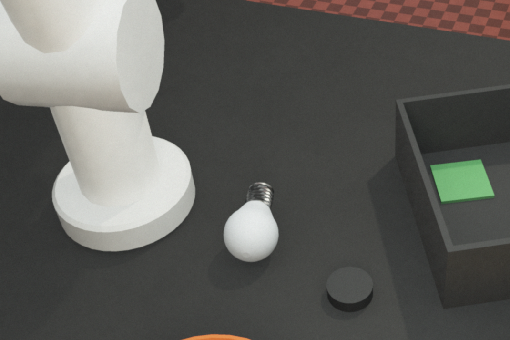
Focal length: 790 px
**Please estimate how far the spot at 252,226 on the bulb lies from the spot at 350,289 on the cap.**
10.2 cm

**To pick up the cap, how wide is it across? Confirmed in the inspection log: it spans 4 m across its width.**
It looks closer to 4 cm, so I'd double-check that 4 m.

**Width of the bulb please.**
4.3 cm

